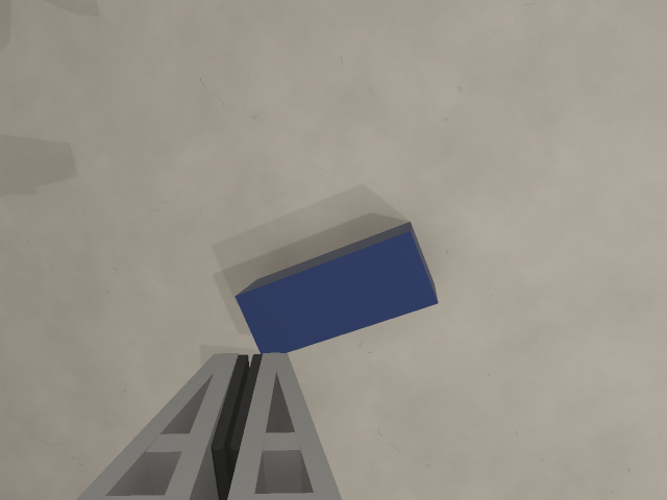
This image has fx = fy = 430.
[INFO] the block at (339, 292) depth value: 27.6 centimetres
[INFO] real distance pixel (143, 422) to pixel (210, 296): 13.6 centimetres
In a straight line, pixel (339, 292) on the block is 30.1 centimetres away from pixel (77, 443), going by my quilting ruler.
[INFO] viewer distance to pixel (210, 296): 34 centimetres
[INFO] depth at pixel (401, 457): 33.9 centimetres
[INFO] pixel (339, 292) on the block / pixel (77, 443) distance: 30.1 centimetres
